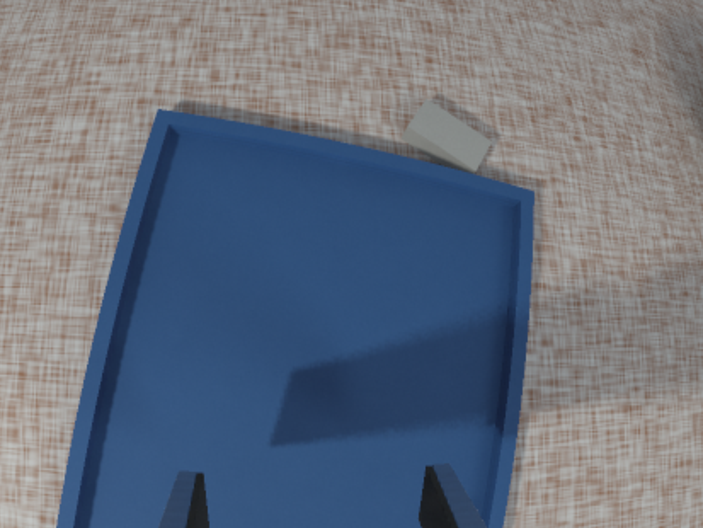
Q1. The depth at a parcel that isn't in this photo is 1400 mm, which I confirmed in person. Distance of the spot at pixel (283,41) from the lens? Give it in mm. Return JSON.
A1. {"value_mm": 245}

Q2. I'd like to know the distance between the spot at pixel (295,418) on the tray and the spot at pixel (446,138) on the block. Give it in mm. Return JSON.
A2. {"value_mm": 129}

